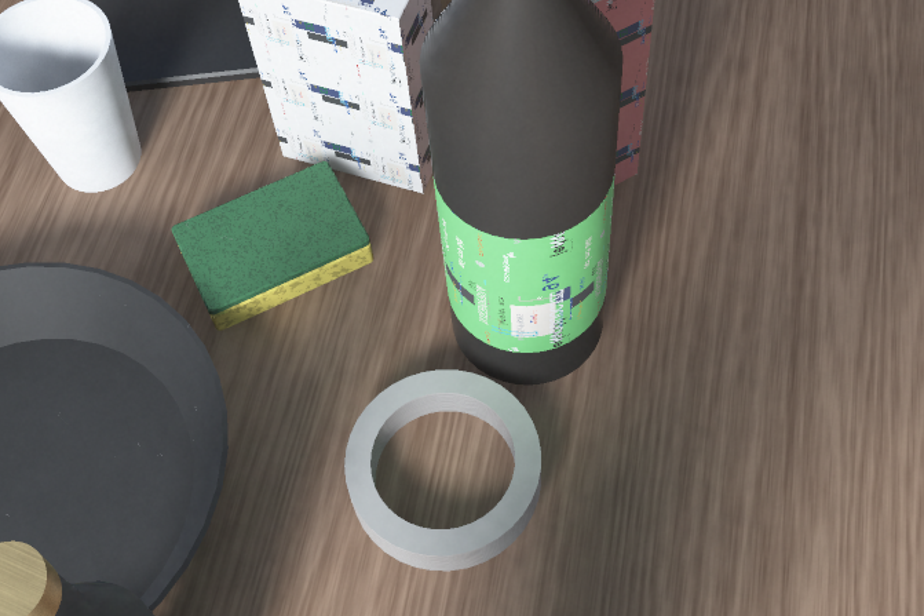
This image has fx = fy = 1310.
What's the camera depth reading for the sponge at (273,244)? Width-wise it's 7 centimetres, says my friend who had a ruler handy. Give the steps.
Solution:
True size ≈ 7.0 cm (your figure)
Edges: (251, 192), (298, 296)
Apparent size = √((298 − 251)² + (296 − 192)²) = 114 px
Depth = focal length × true size / apparent size = 1310 × 7.0 / 114 = 80.4 cm
